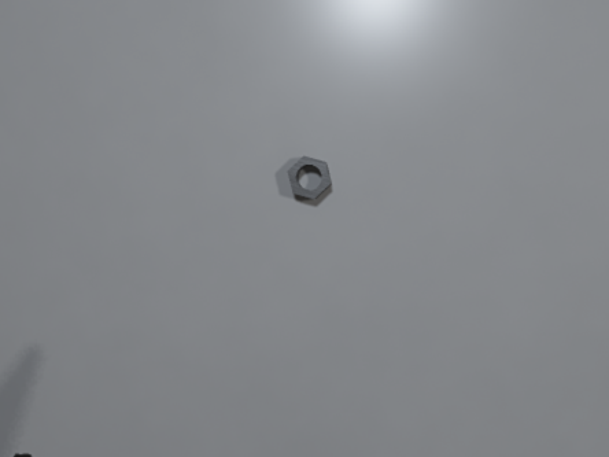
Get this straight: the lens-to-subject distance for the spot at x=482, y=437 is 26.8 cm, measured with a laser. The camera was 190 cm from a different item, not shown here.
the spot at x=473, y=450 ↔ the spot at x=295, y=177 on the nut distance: 13 cm
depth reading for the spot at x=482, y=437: 26.8 cm
